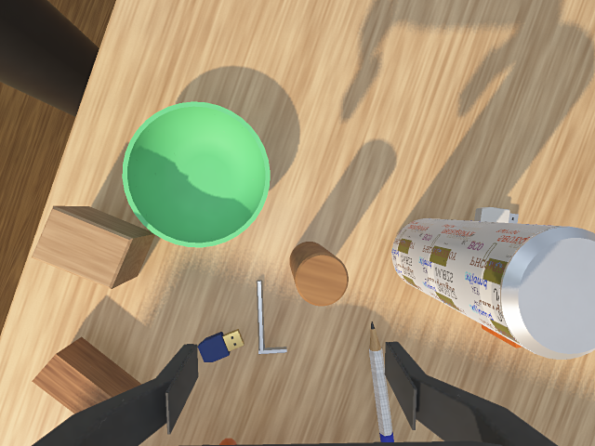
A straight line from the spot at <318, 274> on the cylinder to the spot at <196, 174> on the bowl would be 120 millimeters long.
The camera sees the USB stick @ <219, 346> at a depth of 251 millimeters.
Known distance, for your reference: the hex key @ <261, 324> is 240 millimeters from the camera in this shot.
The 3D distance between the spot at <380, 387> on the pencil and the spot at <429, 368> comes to 41 millimeters.
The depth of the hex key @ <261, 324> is 240 millimeters.
